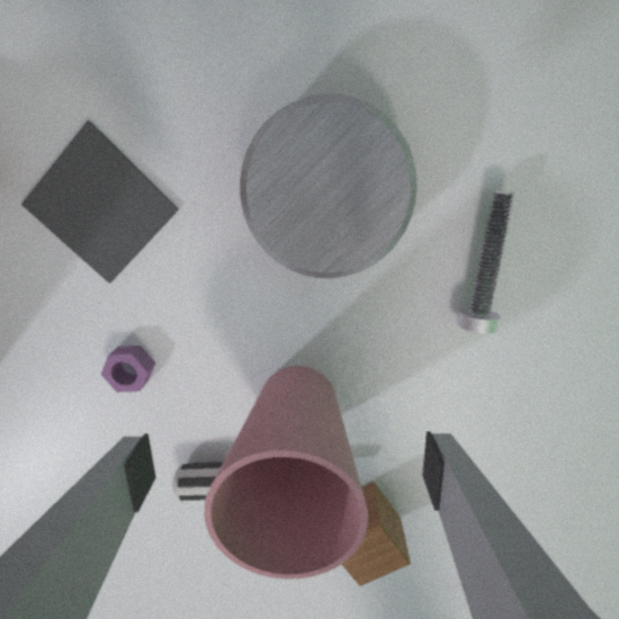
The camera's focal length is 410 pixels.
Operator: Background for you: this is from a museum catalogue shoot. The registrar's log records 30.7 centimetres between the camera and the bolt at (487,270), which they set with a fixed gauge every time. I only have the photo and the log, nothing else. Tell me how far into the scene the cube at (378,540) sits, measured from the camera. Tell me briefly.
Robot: Relative to the camera, the cube at (378,540) sits at a depth of 35.4 centimetres.
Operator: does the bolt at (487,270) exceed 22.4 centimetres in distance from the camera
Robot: Yes.
